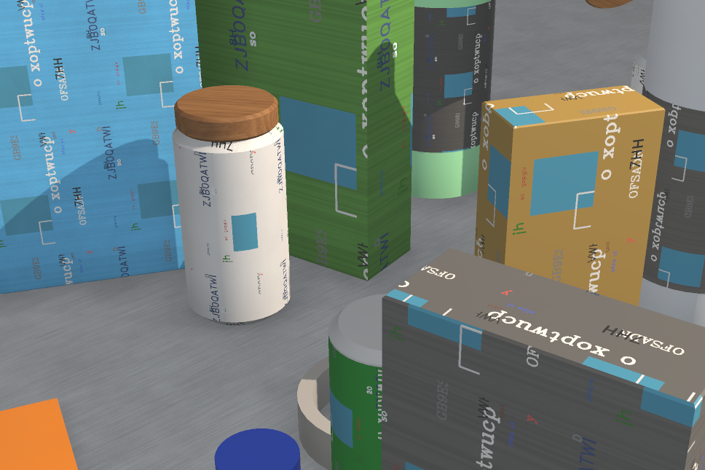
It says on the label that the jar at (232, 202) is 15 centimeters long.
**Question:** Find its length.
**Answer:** 15 centimeters

